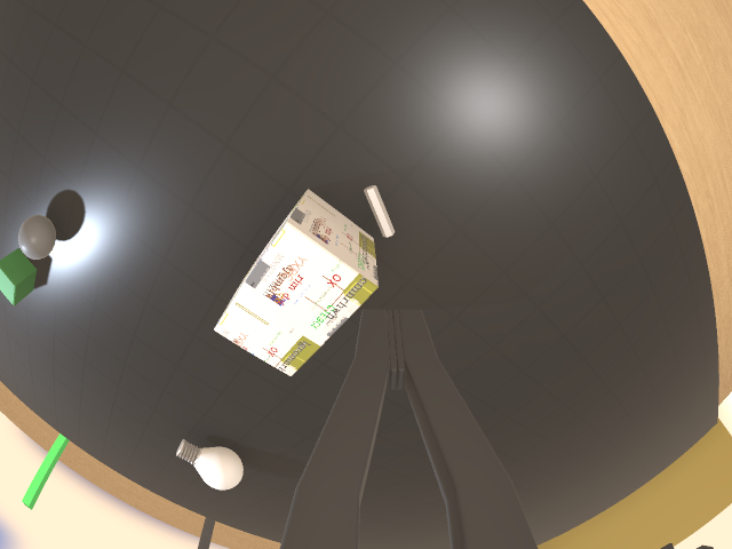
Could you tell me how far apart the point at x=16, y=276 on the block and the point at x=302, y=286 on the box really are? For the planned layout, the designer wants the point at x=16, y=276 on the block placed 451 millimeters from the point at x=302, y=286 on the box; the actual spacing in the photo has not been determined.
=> roughly 345 millimeters
